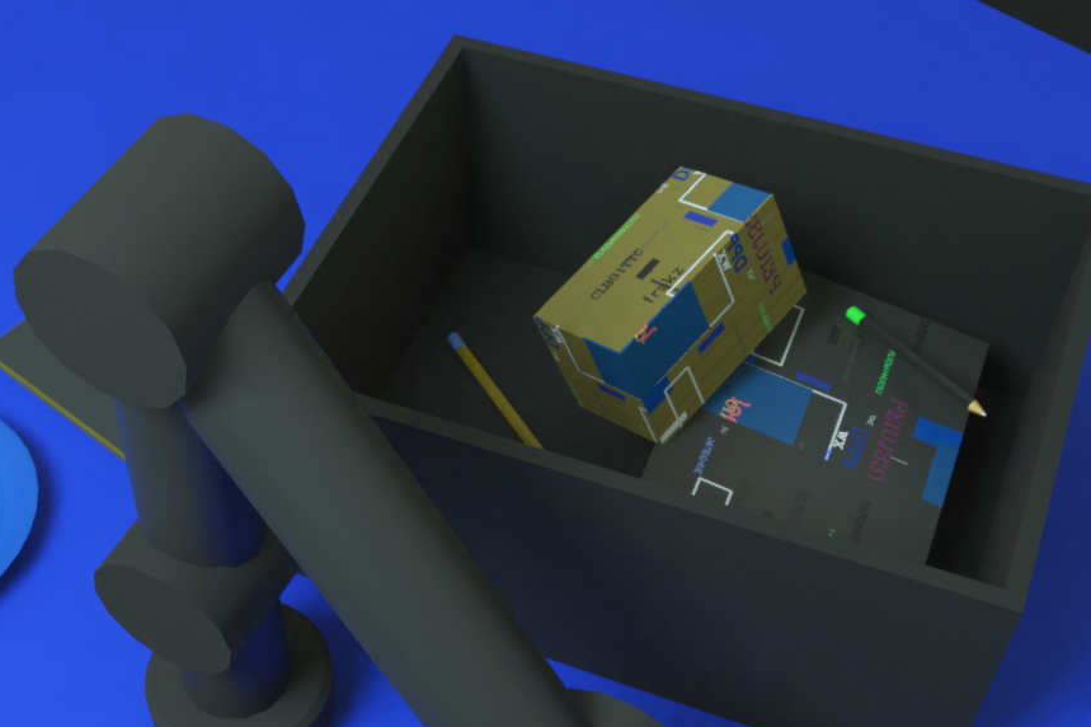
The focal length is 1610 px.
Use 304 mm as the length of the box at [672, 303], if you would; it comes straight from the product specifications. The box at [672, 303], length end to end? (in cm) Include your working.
True size = 30.4 cm (from the question)
Answer: 30.4 cm
